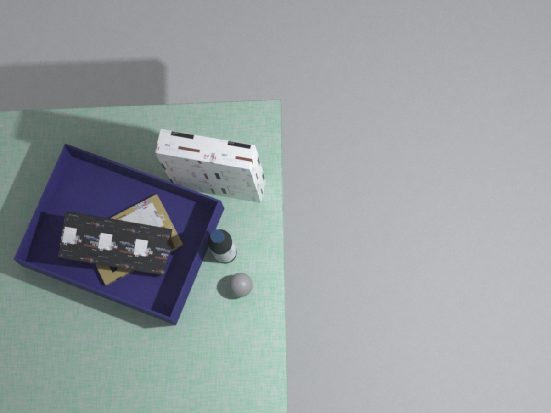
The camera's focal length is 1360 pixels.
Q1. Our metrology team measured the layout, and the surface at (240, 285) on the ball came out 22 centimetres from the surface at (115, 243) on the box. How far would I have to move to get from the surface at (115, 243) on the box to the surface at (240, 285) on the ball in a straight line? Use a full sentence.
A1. From the surface at (115, 243) on the box to the surface at (240, 285) on the ball it is 22 centimetres.

